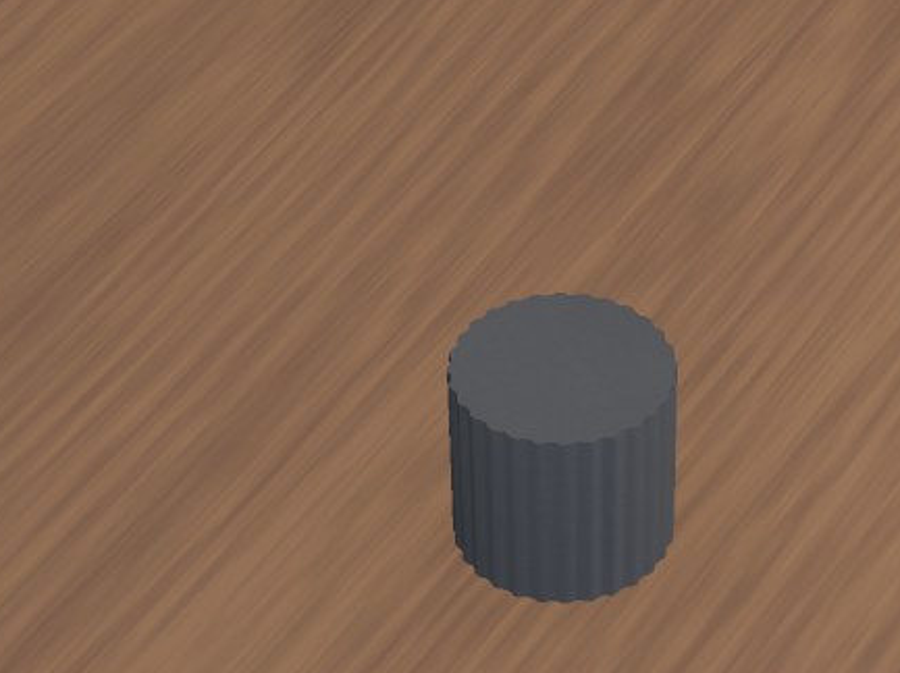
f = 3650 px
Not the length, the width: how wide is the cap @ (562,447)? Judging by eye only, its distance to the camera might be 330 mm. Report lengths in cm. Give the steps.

Depth ≈ 41.8 cm
Endpoints: (450, 448), (674, 448)
Size in pixels = 674 − 450 = 224 px
Real size = depth × size in pixels / focal length = 41.8 × 224 / 3650 = 2.6 cm
